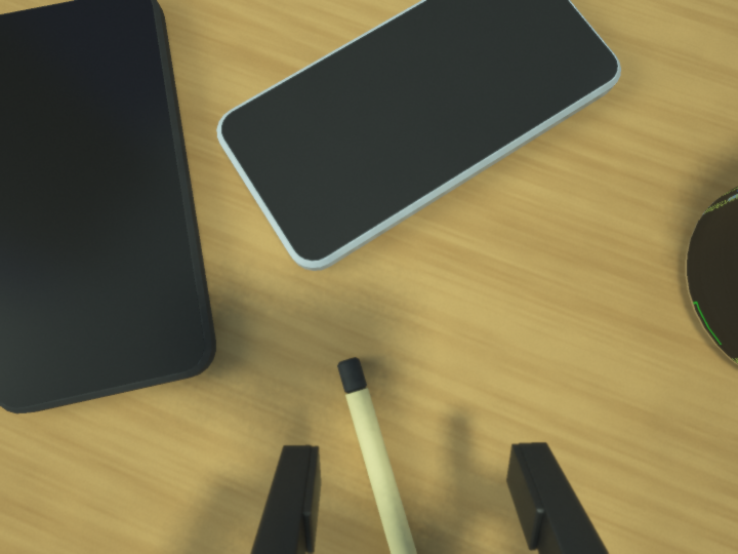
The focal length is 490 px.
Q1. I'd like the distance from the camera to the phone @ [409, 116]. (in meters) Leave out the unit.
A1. 0.175

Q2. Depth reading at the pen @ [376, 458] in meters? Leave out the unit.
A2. 0.153

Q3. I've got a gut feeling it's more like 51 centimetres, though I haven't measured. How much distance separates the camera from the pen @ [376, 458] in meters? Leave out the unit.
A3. 0.153

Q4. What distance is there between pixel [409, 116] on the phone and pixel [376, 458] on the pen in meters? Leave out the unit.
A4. 0.118

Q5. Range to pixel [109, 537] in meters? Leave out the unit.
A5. 0.157

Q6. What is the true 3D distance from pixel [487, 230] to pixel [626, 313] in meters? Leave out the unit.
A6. 0.056

